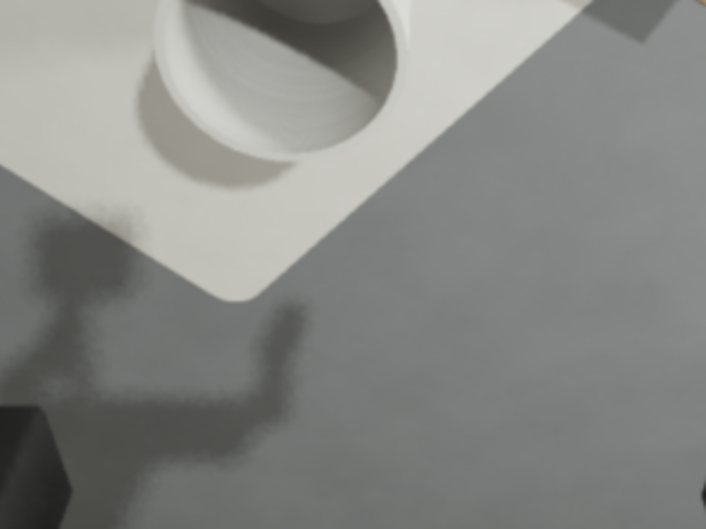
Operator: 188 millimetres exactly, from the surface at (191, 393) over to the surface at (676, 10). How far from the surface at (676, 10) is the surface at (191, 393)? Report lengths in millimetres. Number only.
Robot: 188
